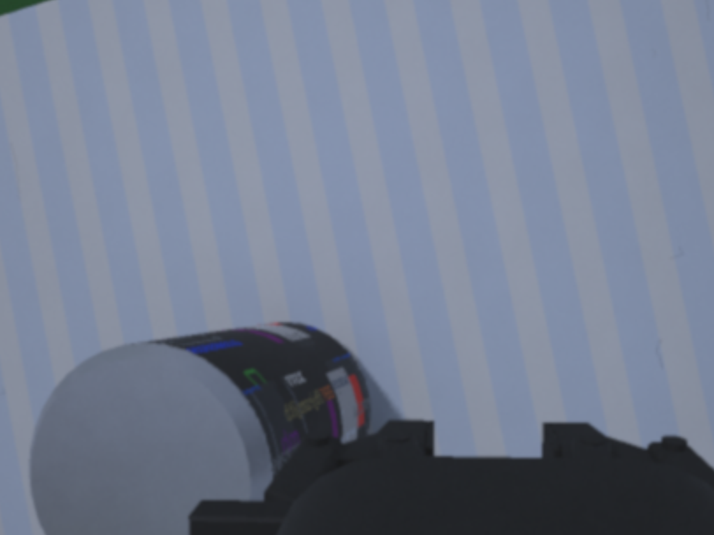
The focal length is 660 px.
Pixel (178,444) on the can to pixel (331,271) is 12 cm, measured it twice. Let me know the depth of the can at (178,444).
18.1 cm.
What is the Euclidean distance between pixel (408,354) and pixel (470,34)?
13.5 cm.
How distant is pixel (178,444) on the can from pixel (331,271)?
12 cm.
